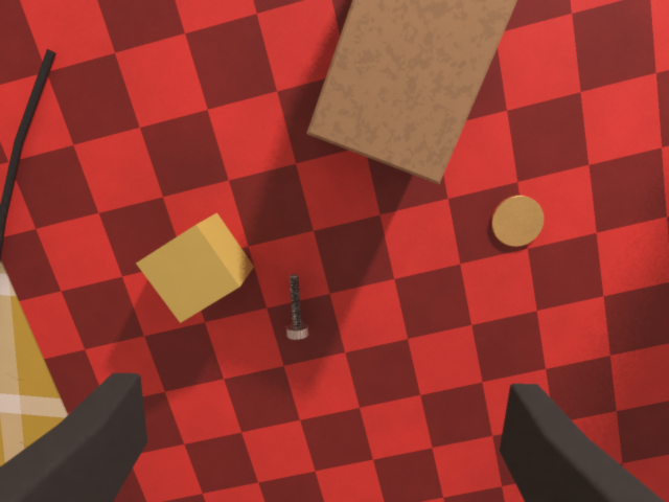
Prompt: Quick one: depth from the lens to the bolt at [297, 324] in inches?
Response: Seen from the camera, the bolt at [297, 324] lies at a depth of 7.5 in.

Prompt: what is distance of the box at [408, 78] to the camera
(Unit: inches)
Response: The camera sees the box at [408, 78] at a depth of 5 in.

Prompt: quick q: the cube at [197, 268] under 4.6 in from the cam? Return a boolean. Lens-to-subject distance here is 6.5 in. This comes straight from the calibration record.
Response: false

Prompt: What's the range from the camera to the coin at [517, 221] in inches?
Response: The scene depth at the coin at [517, 221] is 7.3 in.

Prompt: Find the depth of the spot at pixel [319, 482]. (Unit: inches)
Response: In camera coordinates, the spot at pixel [319, 482] has a depth of 8.6 in.

